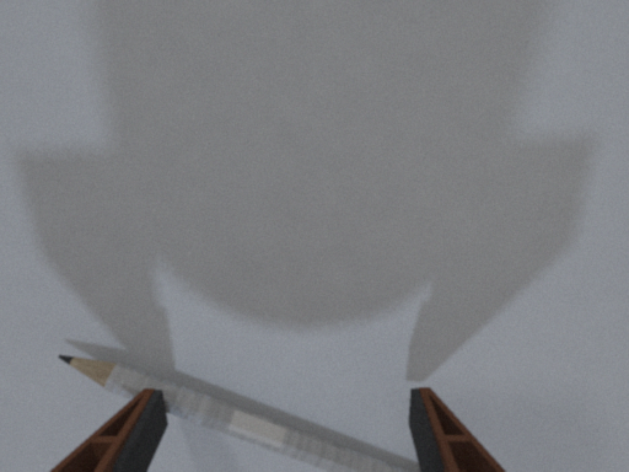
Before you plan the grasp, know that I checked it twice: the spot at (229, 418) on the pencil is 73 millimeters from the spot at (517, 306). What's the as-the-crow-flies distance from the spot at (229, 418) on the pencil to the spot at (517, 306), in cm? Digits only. 7.3
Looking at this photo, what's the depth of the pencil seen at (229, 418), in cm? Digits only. 10.1
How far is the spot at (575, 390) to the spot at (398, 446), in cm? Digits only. 4.7
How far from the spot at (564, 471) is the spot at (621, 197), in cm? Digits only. 7.9
